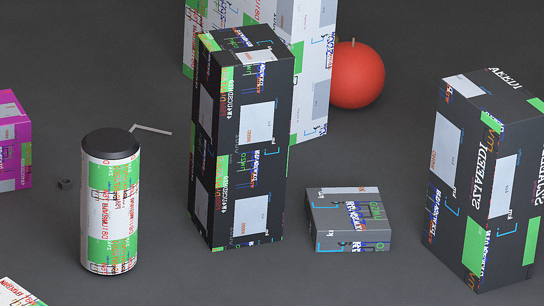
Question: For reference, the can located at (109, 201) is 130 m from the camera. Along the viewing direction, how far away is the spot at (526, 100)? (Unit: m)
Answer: 1.76 m

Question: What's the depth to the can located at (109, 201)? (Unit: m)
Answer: I think there's been a mix-up: it looks like 1.76 m, not 130 m.

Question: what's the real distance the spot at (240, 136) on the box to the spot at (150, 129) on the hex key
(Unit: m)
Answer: 0.26 m

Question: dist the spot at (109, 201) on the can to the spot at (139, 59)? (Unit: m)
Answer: 0.44 m

